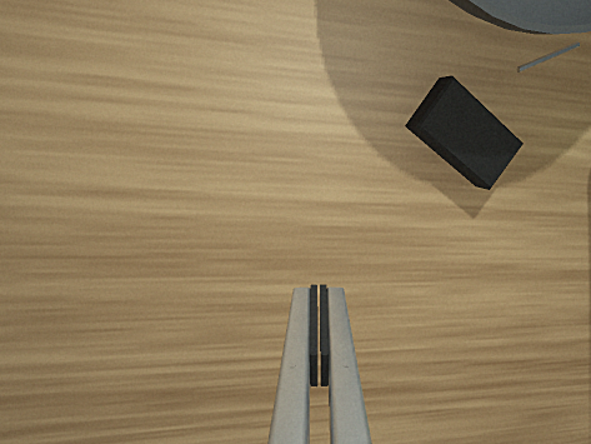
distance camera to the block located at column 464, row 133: 0.21 m
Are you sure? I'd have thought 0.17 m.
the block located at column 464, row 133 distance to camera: 0.21 m
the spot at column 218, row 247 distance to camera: 0.215 m
